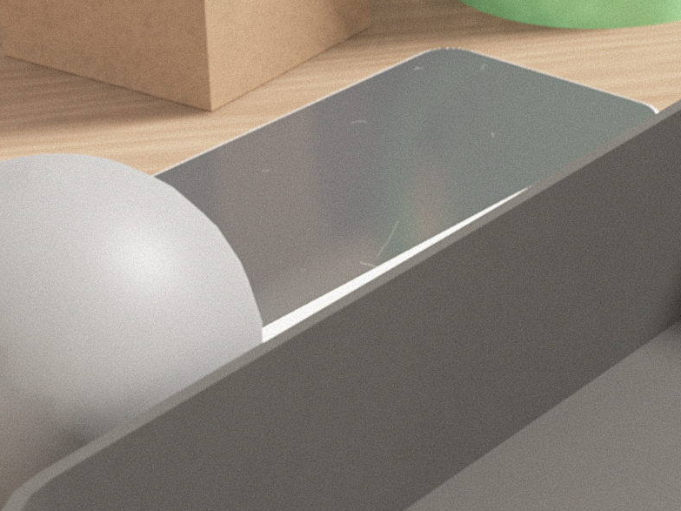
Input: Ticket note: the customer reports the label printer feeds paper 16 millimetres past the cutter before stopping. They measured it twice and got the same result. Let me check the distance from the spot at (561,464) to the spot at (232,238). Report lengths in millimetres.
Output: Approx. 100 millimetres
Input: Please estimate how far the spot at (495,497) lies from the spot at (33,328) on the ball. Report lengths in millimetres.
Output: Approx. 91 millimetres
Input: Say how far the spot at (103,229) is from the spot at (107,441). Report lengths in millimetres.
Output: Approx. 39 millimetres
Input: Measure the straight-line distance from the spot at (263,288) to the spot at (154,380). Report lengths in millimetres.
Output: Approx. 104 millimetres
